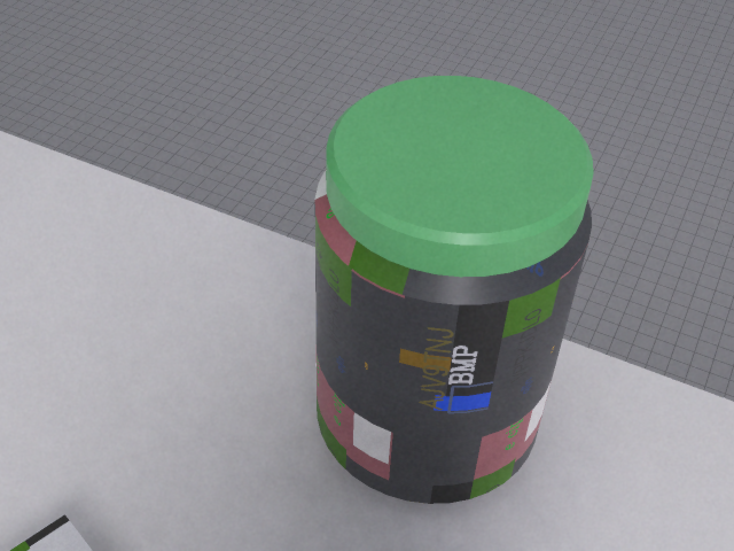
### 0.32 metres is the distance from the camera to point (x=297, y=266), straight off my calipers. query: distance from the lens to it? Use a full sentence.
Point (x=297, y=266) sits 0.32 metres from the camera.

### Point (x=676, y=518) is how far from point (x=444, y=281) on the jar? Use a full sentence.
The straight-line distance between point (x=444, y=281) on the jar and point (x=676, y=518) is 0.108 metres.

